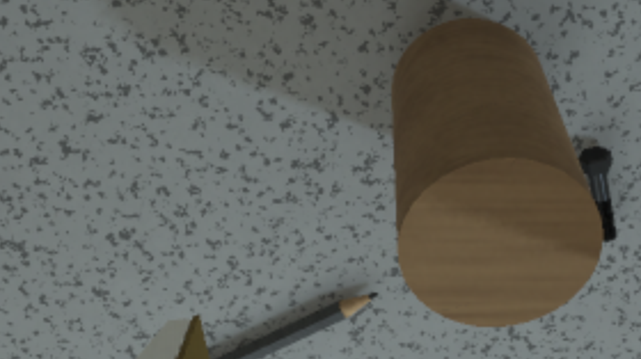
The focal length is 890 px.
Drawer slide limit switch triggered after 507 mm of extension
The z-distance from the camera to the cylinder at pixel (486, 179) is 185 mm.
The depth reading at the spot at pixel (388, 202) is 286 mm.
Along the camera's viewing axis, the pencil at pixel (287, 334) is 308 mm out.
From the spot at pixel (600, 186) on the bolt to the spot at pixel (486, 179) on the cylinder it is 100 mm.
